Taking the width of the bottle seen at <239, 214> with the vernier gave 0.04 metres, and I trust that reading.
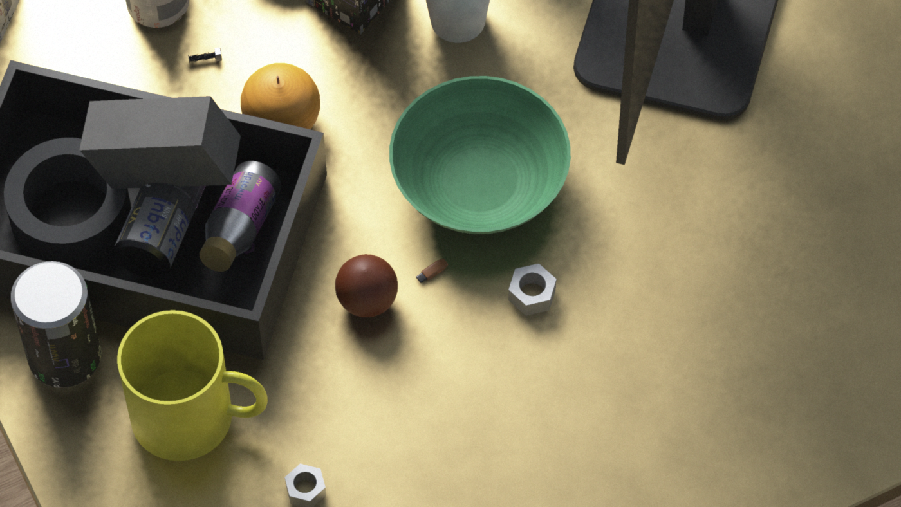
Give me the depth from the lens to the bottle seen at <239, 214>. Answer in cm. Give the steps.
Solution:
Physical size ≈ 4.0 cm (as stated)
Edge pixels: (216, 205), (259, 228)
Size in pixels = √((259 - 216)² + (228 - 205)²) = 49 px
Focal length ≈ 3040 px
Depth = focal length × physical size / size in pixels = 3040 × 4.0 / 49 = 248.2 cm
